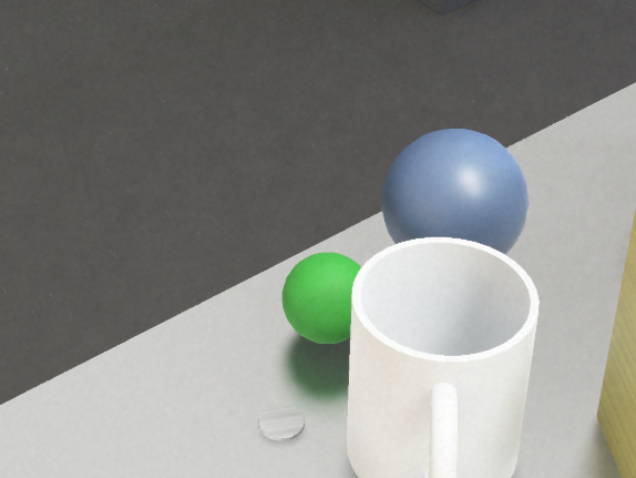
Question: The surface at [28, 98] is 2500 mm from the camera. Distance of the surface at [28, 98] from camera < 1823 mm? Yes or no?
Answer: No

